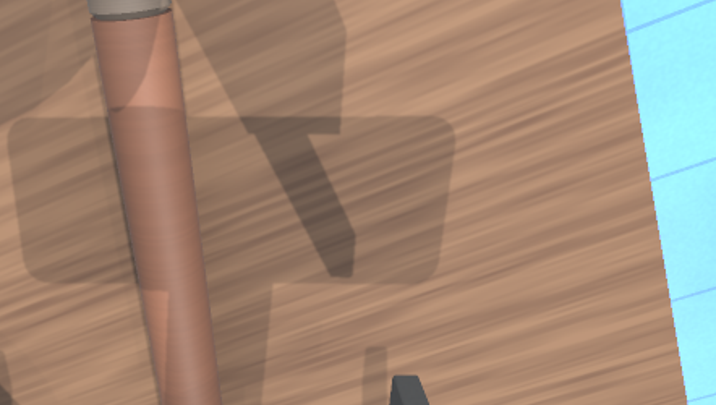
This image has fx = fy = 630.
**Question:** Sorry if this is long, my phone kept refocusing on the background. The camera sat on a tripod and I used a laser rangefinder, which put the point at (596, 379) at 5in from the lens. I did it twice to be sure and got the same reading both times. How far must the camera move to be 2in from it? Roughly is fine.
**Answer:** Going by the figure you gave, it's 3in.

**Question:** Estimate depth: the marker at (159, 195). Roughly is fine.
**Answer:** The depth is 3in.

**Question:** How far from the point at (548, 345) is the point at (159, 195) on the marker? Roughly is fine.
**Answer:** I get 3in.

